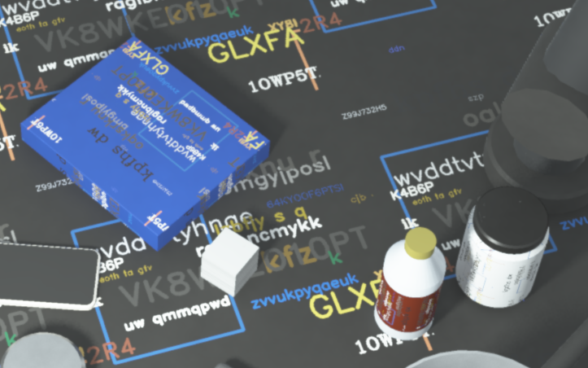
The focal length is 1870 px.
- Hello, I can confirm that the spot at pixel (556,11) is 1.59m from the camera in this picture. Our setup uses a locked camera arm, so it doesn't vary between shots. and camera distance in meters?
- 1.59m
